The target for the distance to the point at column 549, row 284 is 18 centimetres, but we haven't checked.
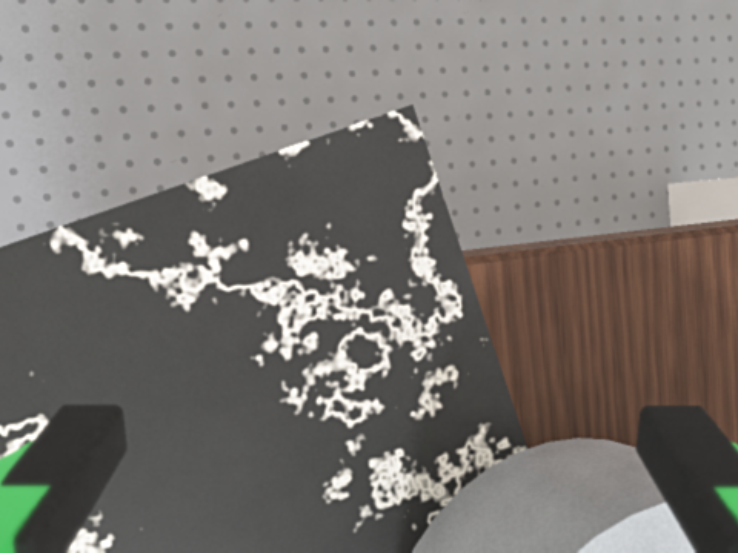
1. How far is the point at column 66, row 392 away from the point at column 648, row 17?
106 centimetres.
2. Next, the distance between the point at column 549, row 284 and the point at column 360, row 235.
5 centimetres.
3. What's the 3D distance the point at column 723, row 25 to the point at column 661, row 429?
114 centimetres.
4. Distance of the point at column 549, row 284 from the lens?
21 centimetres.
